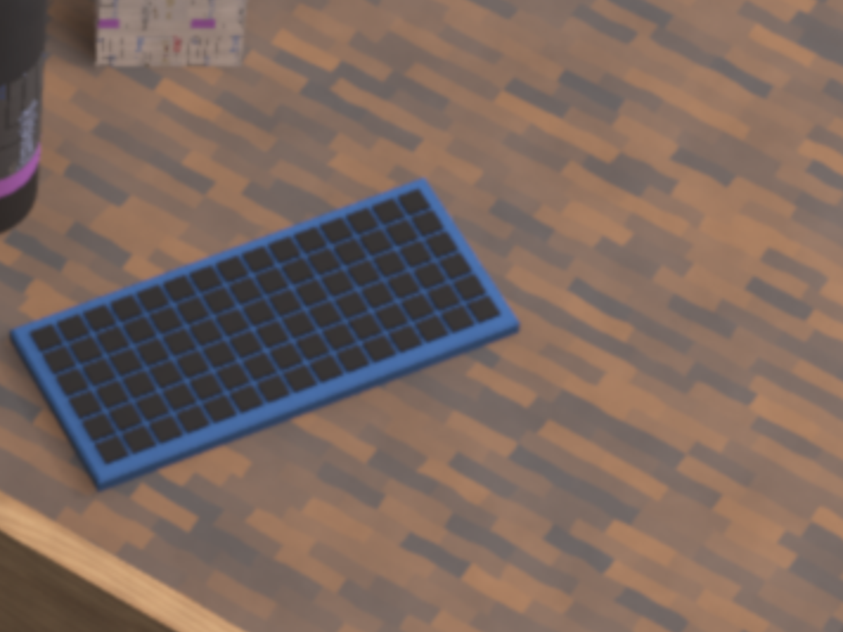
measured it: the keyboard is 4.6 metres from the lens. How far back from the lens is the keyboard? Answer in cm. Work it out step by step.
Depth ≈ 460.0 cm (given)
There's nothing to calculate: the depth is 460.0 cm.
